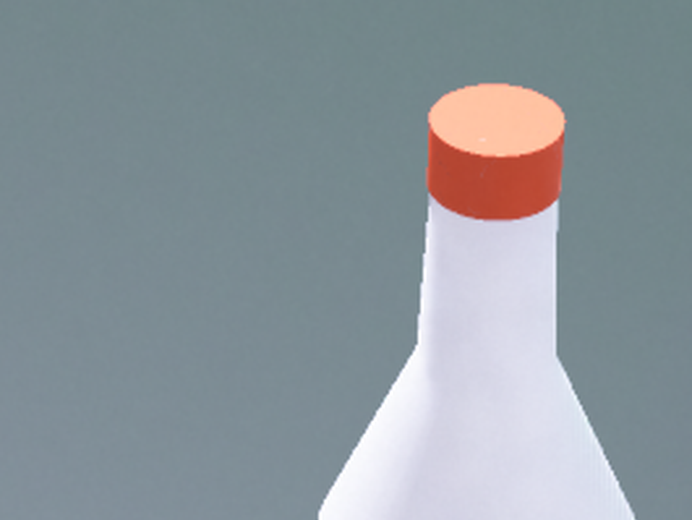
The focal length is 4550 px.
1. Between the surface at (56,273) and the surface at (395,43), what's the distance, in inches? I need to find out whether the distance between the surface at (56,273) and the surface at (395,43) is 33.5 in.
7.4 in
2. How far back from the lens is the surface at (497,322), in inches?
40.4 in
